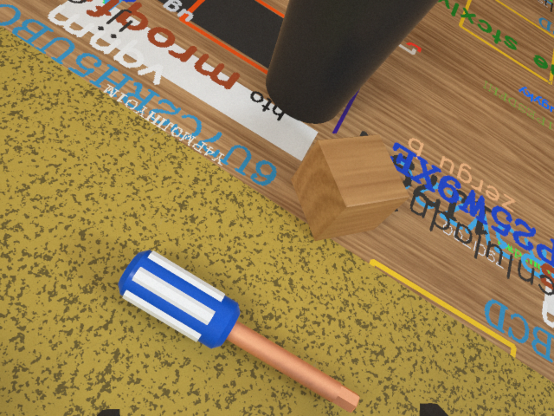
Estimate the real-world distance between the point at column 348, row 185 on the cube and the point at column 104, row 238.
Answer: The distance is about 0.119 m.
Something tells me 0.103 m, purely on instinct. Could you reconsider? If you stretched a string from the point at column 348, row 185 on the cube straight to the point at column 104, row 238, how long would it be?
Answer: The distance is about 0.119 m.
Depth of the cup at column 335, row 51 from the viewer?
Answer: Looks like 0.255 m.
